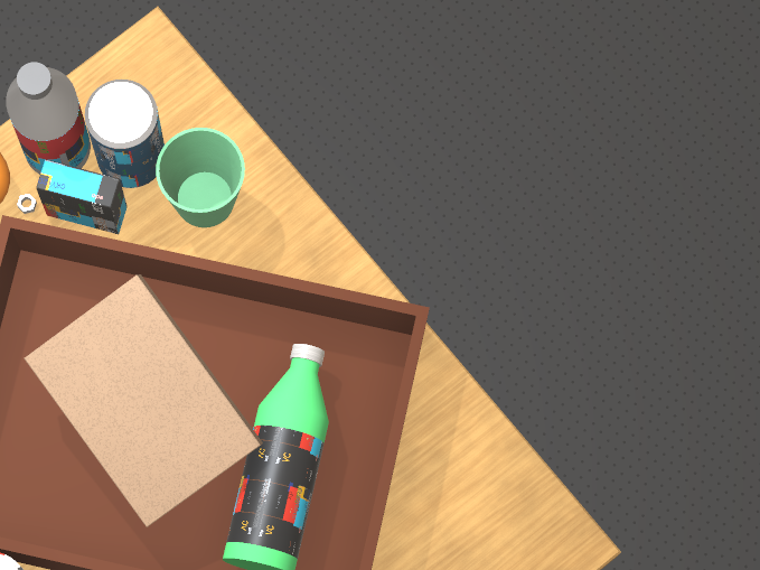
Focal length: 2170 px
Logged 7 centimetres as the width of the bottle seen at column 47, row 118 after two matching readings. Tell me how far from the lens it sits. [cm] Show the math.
Physical size: about 7.0 cm (given)
Endpoints: (14, 128), (80, 108)
Apparent size = sqrt((80 - 14)^2 + (128 - 108)^2) = 69 px
Distance = focal length * physical size / apparent size = 2170 * 7.0 / 69 = 220.1 cm
